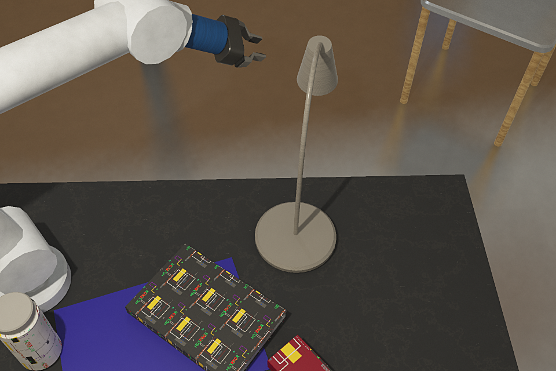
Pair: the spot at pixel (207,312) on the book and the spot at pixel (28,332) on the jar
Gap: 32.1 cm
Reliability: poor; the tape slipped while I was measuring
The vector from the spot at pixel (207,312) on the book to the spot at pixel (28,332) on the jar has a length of 28.3 cm.
